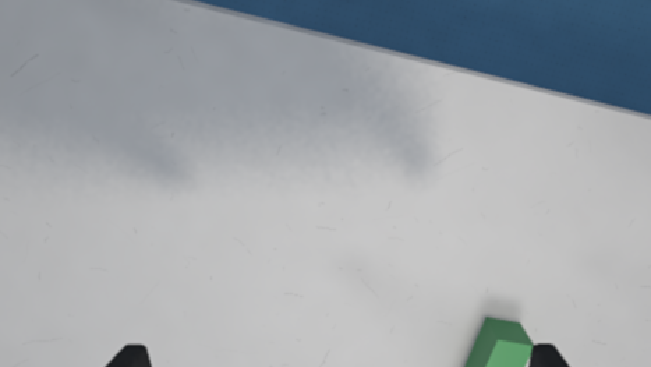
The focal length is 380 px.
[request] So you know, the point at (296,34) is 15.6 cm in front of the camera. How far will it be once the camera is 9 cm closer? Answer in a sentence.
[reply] That would be 6.6 cm.
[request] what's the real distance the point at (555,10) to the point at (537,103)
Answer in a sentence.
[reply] I get 74.4 cm.
